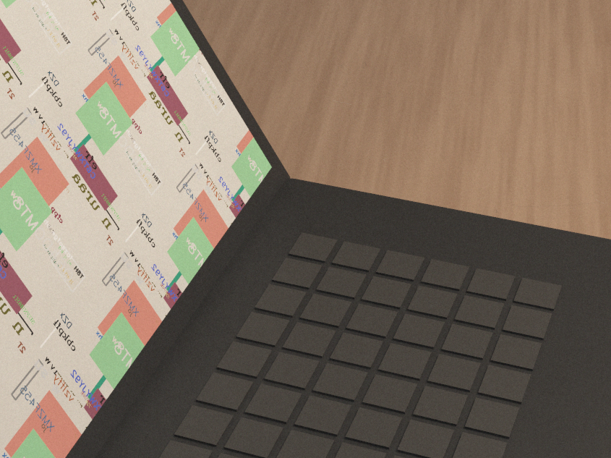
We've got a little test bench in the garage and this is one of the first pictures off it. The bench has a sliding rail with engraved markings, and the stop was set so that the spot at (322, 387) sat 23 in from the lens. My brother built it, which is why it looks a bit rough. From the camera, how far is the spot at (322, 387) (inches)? 23
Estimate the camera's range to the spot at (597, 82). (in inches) 33
